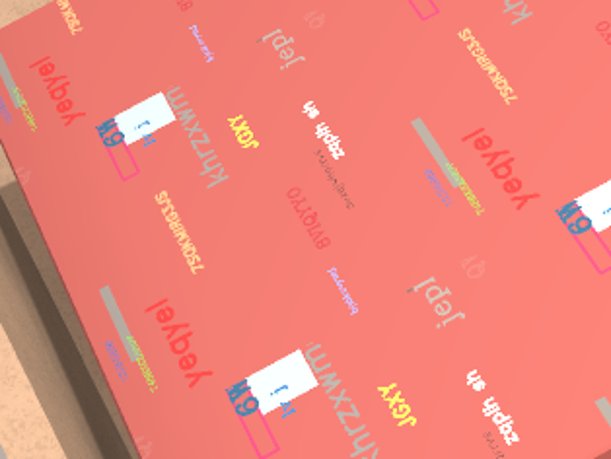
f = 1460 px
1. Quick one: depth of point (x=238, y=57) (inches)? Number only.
15.3
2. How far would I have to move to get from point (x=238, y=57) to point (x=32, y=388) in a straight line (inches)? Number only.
4.9
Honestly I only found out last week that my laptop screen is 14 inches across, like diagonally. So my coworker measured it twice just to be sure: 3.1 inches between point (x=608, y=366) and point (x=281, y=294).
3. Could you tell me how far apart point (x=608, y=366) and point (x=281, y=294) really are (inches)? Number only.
3.1
